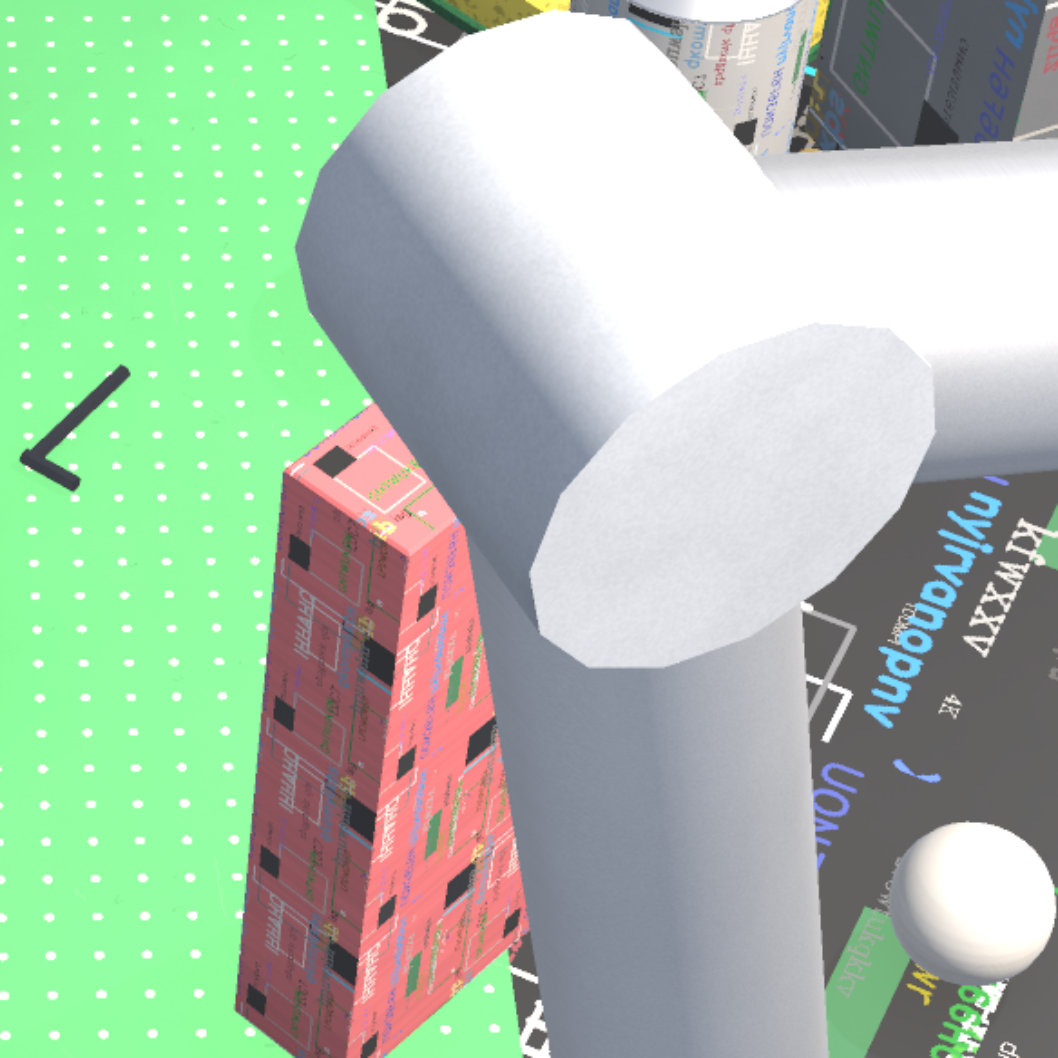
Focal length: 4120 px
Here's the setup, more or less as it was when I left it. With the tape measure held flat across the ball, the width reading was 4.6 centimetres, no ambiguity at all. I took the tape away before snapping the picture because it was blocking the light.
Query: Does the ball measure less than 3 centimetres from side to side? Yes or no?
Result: No.
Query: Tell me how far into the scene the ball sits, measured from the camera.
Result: Around 116.7 centimetres.
